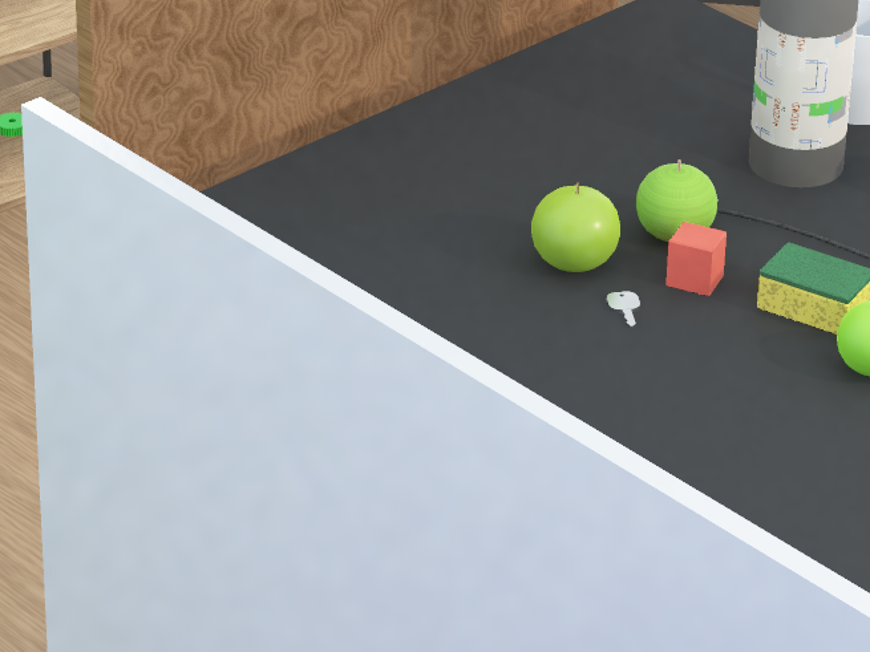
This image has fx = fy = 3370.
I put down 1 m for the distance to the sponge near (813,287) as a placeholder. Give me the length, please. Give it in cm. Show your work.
Distance from the camera ≈ 285.6 cm
Edge pixels: (760, 271), (859, 303)
Size in the image = √((859 − 760)² + (303 − 271)²) = 104 px
True size = distance from the camera × size in the image ÷ focal length = 285.6 × 104 ÷ 3370 = 8.8 cm
